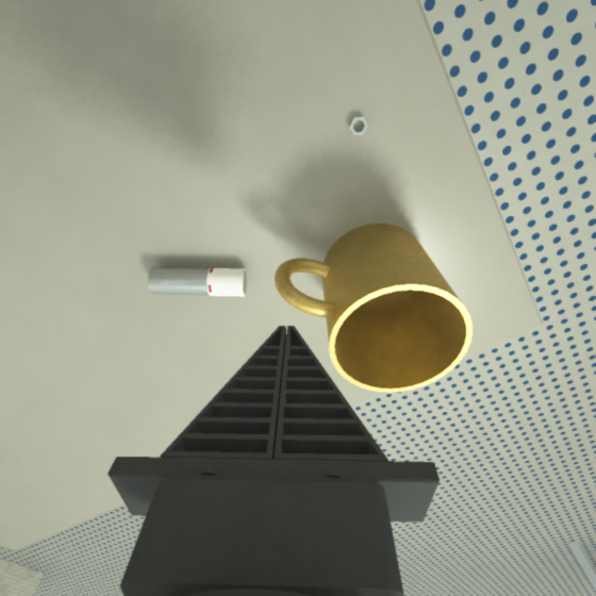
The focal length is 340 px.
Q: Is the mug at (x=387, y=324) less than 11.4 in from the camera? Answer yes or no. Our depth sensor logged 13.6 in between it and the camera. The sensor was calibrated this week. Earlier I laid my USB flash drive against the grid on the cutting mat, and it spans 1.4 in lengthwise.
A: no
